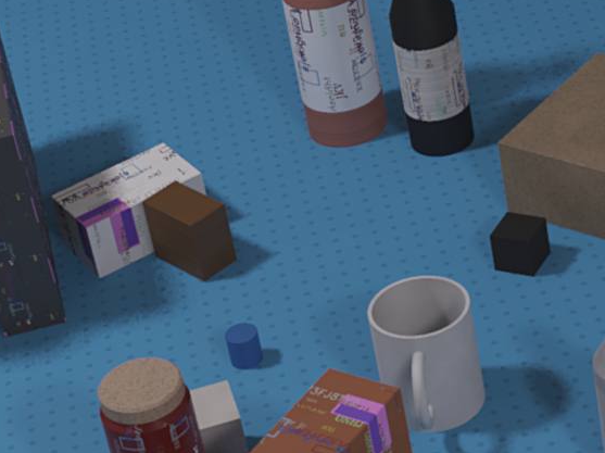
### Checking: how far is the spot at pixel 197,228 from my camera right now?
213 cm

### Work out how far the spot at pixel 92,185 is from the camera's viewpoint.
221 cm

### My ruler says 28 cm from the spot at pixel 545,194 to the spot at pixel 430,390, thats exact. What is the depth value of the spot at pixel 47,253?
207 cm

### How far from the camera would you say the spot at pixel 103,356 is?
206 cm

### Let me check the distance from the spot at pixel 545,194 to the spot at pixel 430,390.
28 cm

